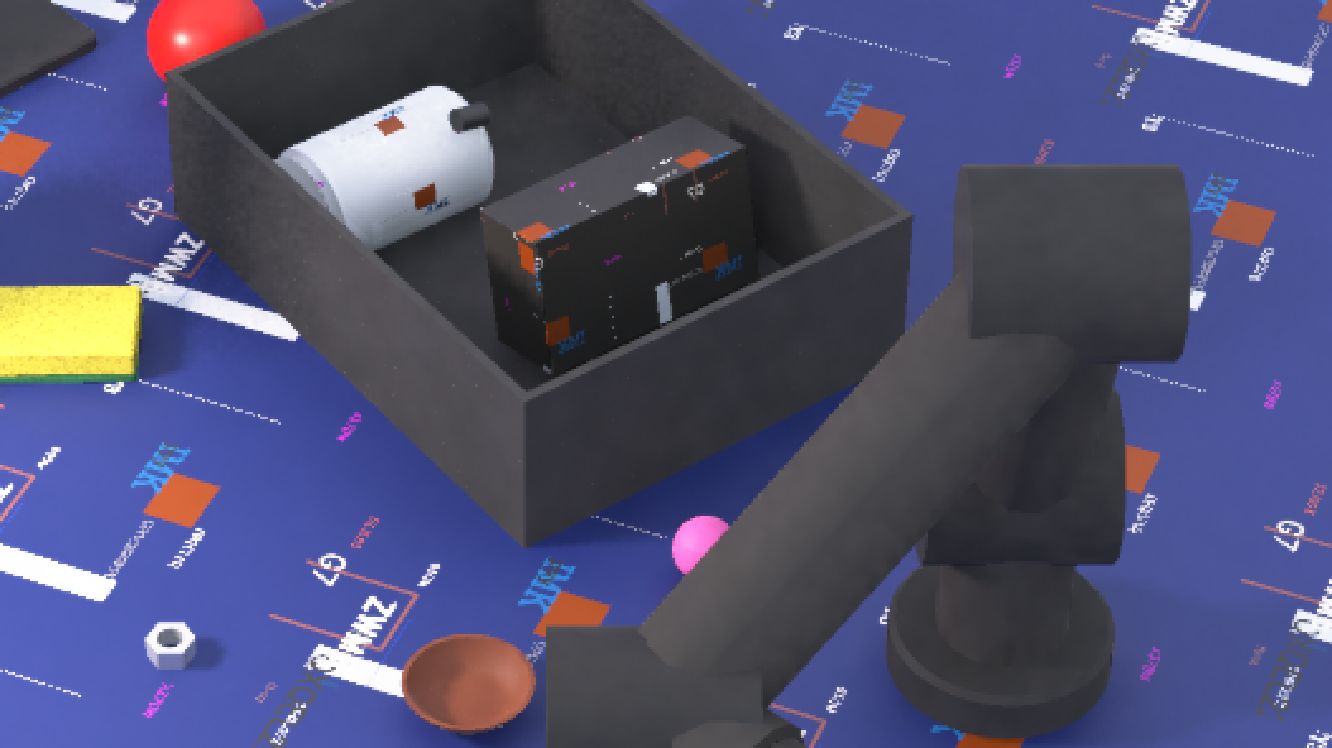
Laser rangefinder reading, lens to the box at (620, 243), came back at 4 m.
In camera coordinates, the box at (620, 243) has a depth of 4 m.
